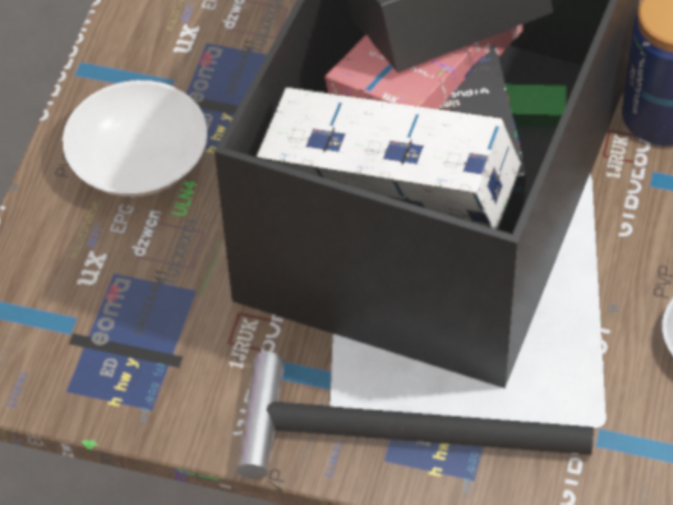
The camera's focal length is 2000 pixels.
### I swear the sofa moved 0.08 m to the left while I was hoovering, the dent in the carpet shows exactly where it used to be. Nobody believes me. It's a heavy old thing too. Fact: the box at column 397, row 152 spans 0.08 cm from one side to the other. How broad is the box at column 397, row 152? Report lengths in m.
That 0.08 cm doesn't fit this picture. I'd estimate 0.08 m.

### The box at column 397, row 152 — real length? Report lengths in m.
0.21 m.

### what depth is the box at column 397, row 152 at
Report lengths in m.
1.64 m.

